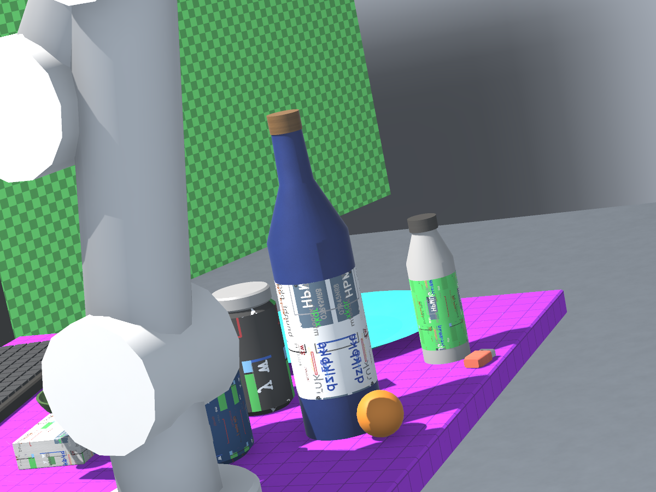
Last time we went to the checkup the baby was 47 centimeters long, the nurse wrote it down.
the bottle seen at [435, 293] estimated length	15 centimeters
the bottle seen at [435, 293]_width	5 centimeters
